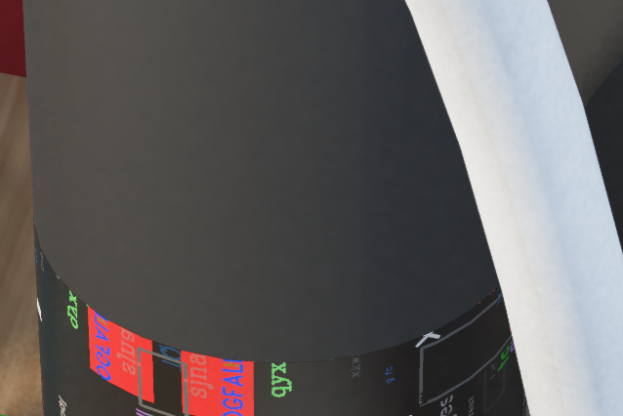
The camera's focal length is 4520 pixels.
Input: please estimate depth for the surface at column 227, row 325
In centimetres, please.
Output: 75.8
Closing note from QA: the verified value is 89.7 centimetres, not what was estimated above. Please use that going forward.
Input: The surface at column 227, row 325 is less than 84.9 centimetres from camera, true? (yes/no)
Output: no
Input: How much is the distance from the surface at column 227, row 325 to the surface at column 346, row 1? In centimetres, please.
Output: 8.2
